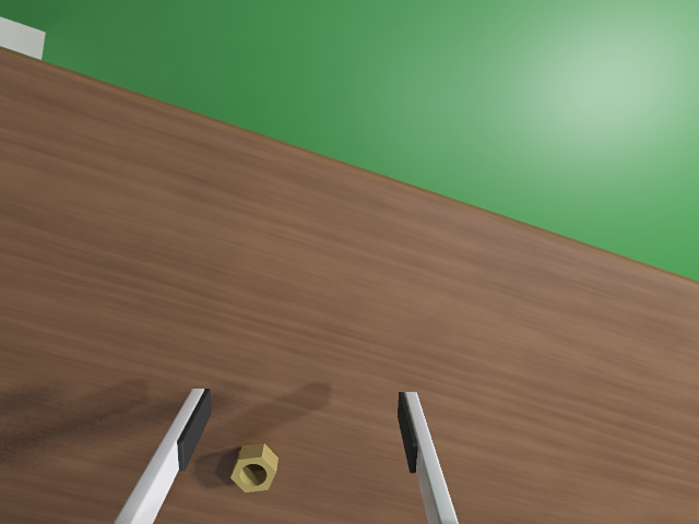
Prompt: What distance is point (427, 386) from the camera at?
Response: 227mm

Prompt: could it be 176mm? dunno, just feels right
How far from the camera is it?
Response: 227mm

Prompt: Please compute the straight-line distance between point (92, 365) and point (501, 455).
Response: 206mm

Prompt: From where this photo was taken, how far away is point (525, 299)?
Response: 217mm

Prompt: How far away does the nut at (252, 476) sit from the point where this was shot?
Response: 232mm

